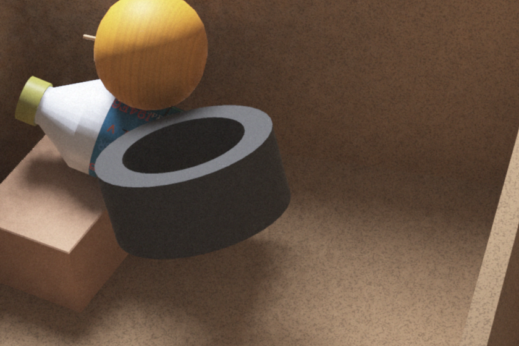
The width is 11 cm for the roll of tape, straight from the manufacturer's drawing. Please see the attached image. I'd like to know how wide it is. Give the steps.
True span ≈ 11.0 cm (from the question)
So the width is 11.0 cm.
